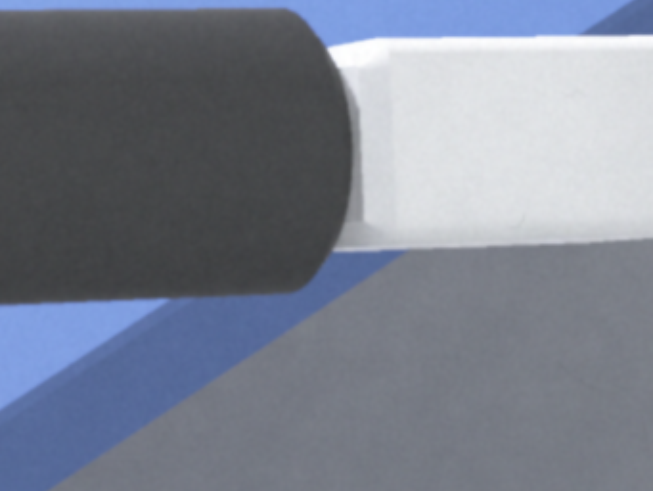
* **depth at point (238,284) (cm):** 58.4
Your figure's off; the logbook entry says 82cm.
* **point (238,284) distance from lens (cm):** 82
